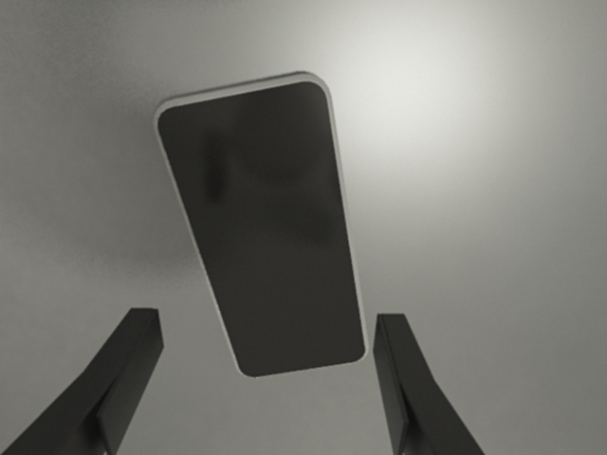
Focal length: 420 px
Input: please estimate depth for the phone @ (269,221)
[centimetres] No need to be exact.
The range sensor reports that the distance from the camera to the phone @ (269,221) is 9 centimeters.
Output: 9 centimeters
